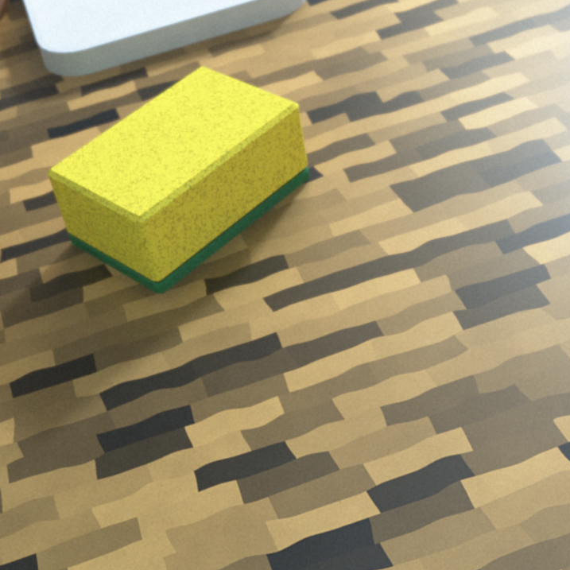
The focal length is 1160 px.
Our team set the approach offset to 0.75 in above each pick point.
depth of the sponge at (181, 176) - 18 in
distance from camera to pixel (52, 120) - 23 in
